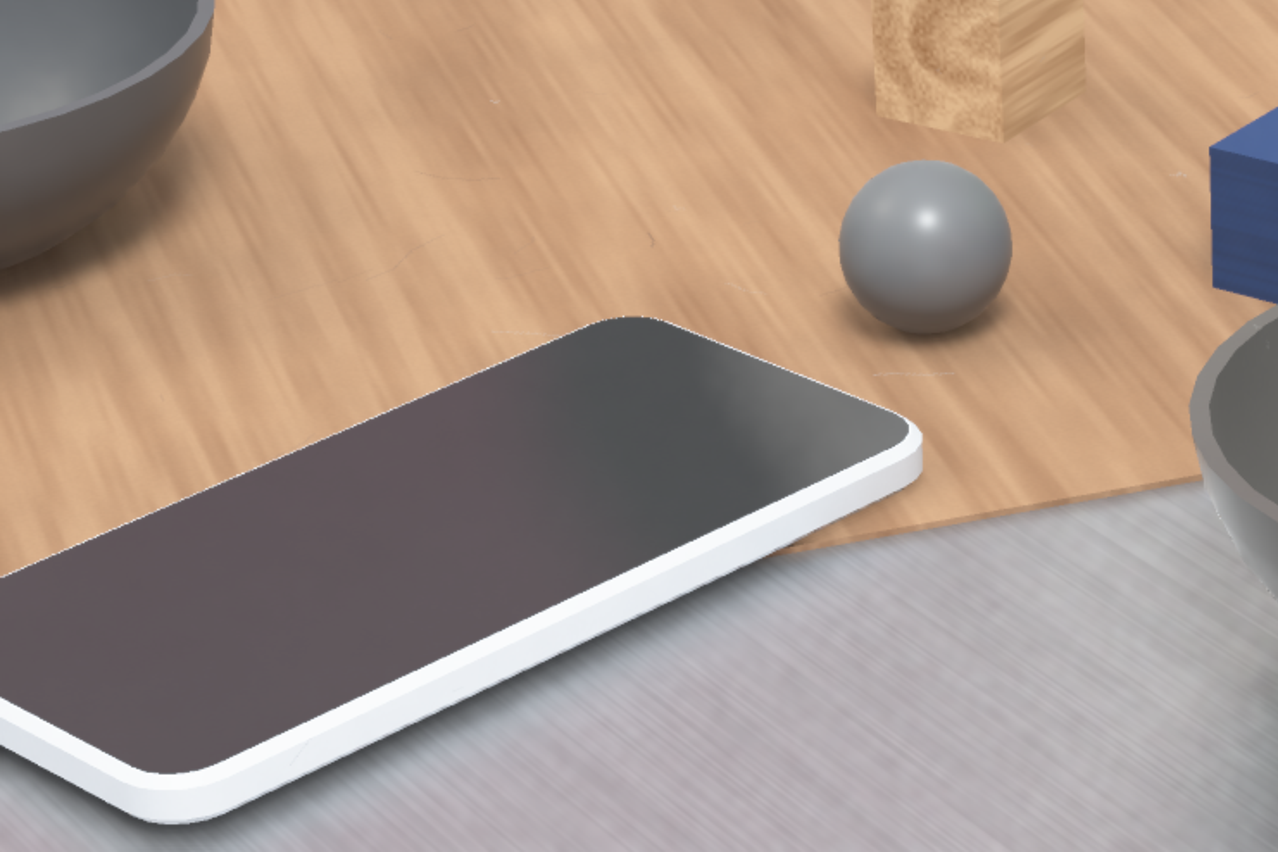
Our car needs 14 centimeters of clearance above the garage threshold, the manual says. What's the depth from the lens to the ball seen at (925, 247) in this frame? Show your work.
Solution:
Real span ≈ 2.9 cm
Edge pixels: (839, 246), (1011, 246)
Apparent span = 1011 − 839 = 172 px
Focal length ≈ 5570 px
Depth = focal length × real span ÷ apparent span = 5570 × 2.9 ÷ 172 = 93.9 cm
